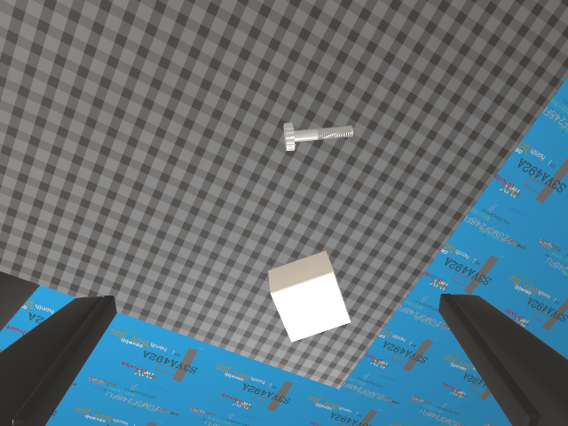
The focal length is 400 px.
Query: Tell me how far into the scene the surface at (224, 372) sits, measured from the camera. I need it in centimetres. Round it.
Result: around 143 cm
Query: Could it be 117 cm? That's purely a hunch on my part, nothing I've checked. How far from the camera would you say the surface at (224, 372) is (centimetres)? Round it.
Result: around 143 cm
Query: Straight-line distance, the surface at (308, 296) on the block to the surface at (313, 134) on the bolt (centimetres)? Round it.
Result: around 15 cm
